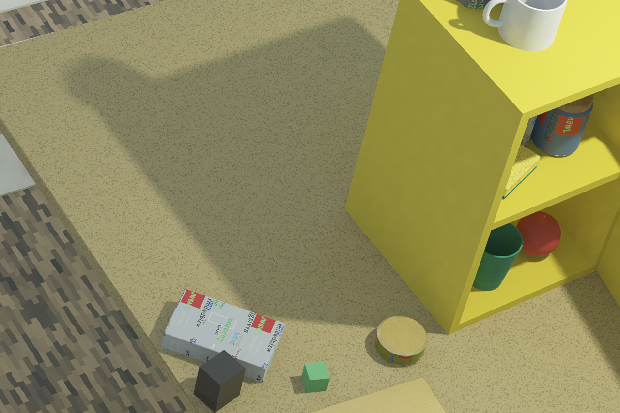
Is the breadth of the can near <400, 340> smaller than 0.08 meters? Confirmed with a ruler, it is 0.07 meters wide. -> Yes.
